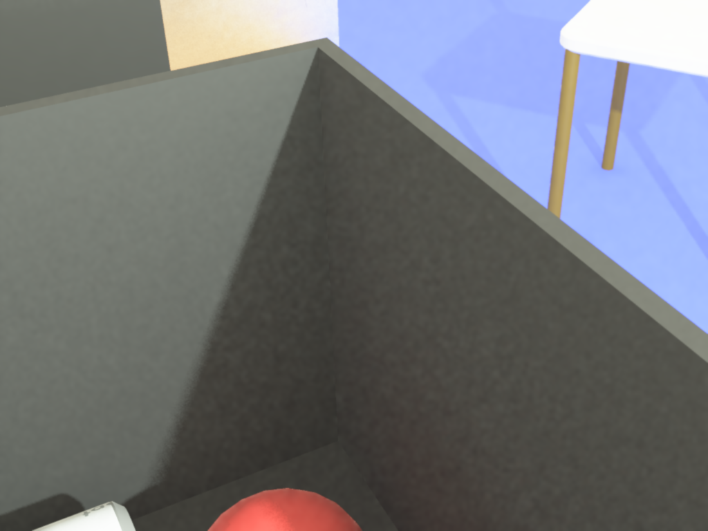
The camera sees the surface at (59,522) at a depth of 364 millimetres.
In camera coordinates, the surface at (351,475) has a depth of 466 millimetres.
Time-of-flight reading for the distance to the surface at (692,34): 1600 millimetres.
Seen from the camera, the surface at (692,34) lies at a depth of 1600 millimetres.
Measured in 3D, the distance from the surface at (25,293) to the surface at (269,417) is 144 millimetres.
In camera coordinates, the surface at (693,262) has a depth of 1847 millimetres.
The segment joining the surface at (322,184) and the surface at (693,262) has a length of 1605 millimetres.
